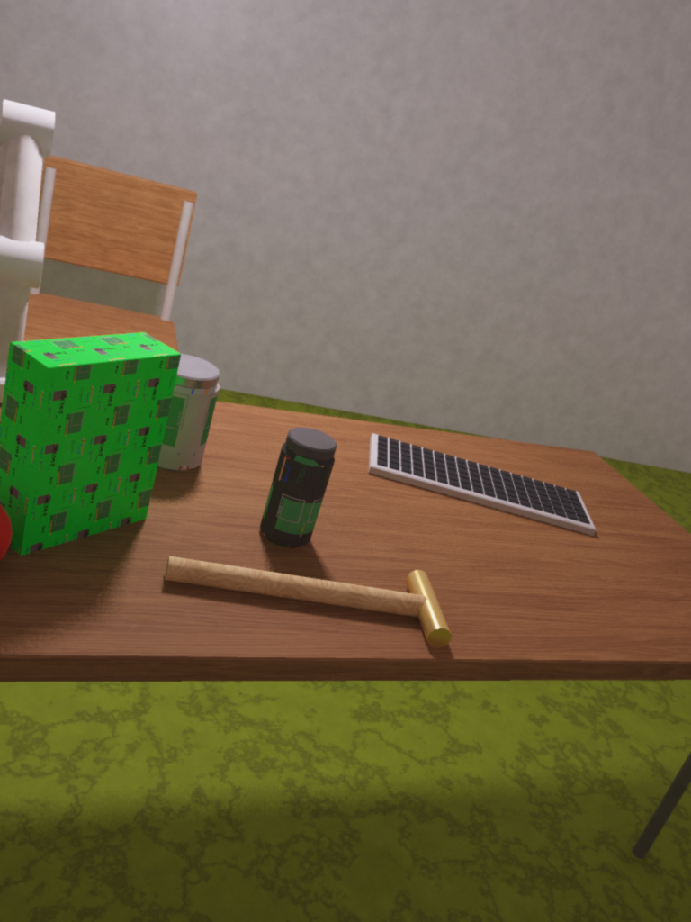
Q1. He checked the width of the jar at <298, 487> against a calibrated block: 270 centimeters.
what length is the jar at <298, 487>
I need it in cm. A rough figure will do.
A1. 14 centimeters.

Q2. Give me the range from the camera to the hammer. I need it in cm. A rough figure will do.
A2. The camera is 92 centimeters from the hammer.

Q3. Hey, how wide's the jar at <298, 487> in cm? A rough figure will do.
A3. 270 centimeters can't be right. It looks like about 6 centimeters.

